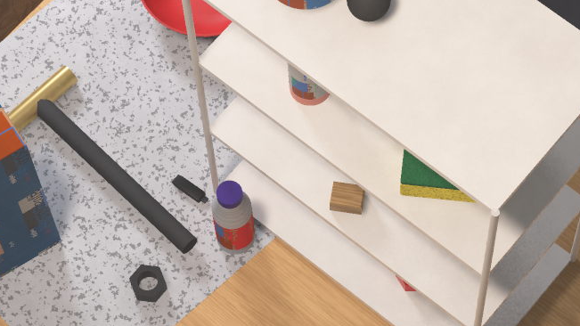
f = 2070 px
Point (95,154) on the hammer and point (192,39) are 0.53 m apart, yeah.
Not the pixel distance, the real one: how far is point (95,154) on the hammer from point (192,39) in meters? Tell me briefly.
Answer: I get 0.53 meters.
